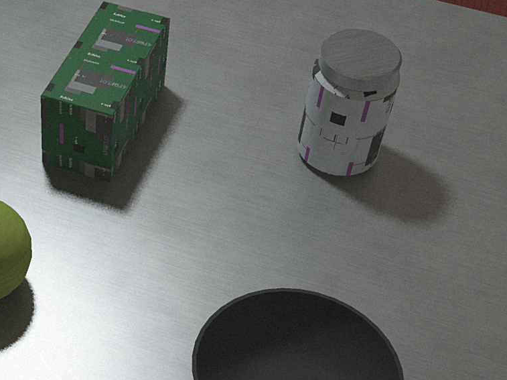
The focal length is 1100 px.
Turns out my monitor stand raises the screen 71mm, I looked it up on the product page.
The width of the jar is 66mm.
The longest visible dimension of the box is 152mm.
